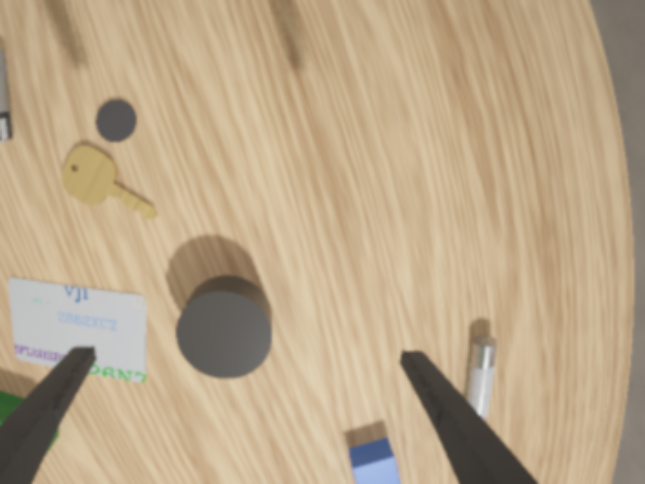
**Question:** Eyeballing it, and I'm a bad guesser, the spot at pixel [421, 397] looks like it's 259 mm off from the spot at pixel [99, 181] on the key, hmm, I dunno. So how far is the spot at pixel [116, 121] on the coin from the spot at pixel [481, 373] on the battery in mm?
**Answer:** 235

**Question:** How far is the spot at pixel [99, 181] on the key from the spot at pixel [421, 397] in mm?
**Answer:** 177

